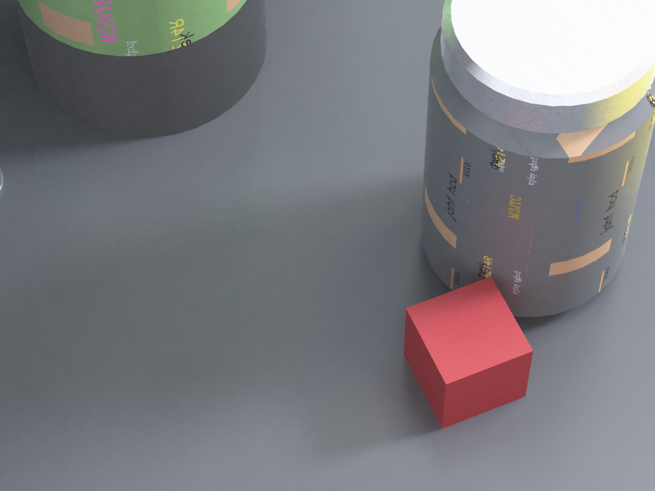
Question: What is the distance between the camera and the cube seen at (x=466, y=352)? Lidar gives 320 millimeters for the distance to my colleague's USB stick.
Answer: 470 millimeters

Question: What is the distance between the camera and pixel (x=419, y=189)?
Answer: 530 millimeters

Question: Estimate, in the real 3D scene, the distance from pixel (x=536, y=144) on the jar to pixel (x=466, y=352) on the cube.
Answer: 66 millimeters

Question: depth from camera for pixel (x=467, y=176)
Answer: 454 millimeters

